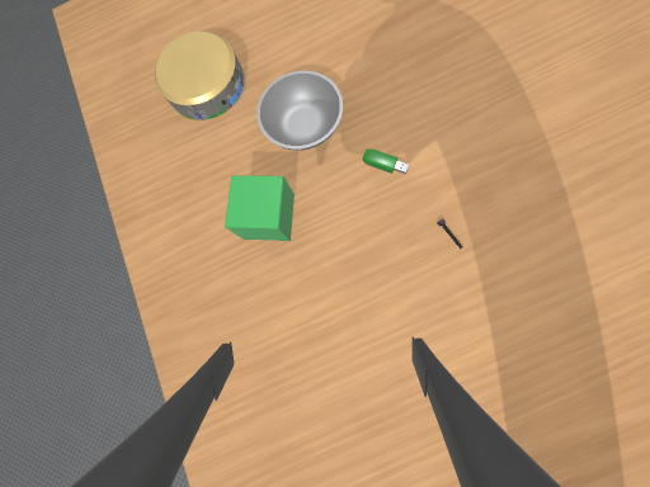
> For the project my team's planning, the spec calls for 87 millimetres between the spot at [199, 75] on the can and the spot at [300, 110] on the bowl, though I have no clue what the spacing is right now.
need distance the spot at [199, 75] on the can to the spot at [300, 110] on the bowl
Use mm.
103 millimetres
